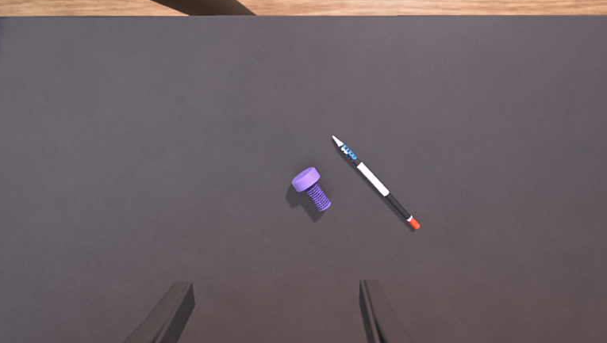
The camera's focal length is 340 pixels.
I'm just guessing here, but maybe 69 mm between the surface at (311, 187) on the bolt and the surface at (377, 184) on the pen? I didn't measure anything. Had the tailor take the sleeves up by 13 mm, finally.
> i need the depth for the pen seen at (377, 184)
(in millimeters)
Roughly 374 millimeters.
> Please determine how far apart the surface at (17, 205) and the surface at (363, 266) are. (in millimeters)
Close to 434 millimeters.
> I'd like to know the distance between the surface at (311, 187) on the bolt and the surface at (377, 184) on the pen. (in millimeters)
It's about 74 millimeters.
